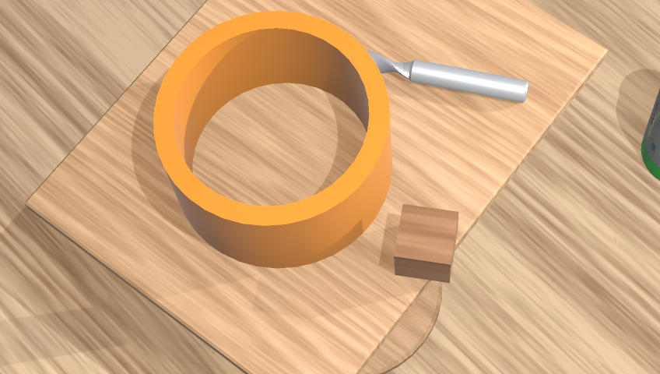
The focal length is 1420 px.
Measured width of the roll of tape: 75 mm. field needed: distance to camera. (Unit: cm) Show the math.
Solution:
True size ≈ 7.5 cm (given)
Endpoints: (170, 183), (387, 93)
Size in the image = √((387 - 170)² + (183 - 93)²) = 235 px
Distance = focal length · true size / size in the image = 1420 · 7.5 / 235 = 45.3 cm
